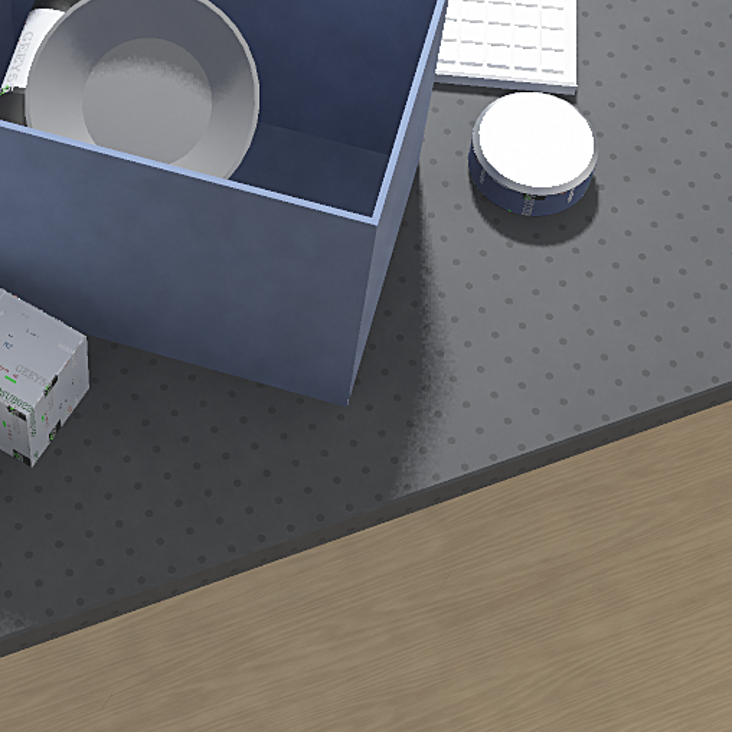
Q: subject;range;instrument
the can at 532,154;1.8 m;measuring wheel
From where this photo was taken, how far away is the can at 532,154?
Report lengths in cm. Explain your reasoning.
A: Distance ≈ 180.0 cm, as given
So the depth is 180.0 cm.
